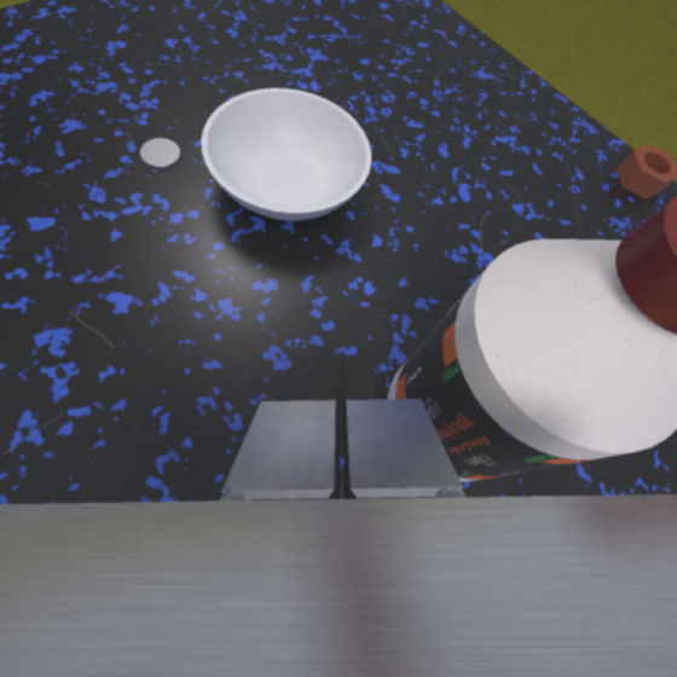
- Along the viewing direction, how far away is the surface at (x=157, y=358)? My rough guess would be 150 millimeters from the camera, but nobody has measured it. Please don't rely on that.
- Roughly 200 millimeters.
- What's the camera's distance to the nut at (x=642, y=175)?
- Roughly 291 millimeters.
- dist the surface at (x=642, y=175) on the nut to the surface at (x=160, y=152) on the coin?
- Roughly 329 millimeters.
